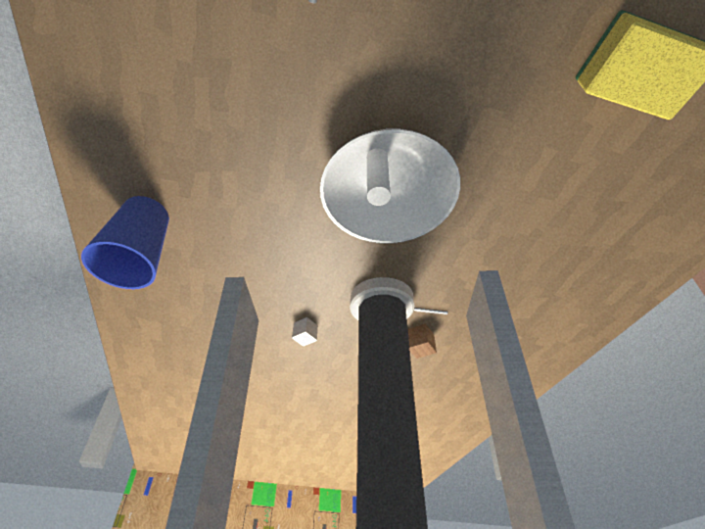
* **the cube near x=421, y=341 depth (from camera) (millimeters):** 650
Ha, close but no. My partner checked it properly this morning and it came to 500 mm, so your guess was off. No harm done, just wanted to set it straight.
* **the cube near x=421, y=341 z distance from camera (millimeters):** 500
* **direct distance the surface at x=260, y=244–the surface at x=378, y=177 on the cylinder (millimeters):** 158
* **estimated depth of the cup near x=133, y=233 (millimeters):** 344
